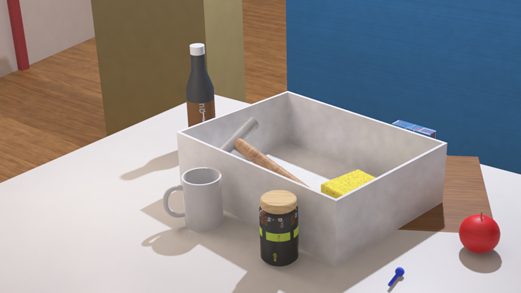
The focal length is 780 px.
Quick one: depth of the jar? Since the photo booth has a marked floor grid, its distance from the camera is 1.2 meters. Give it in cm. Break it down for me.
Depth ≈ 120.0 cm, as given
Answer: 120.0 cm
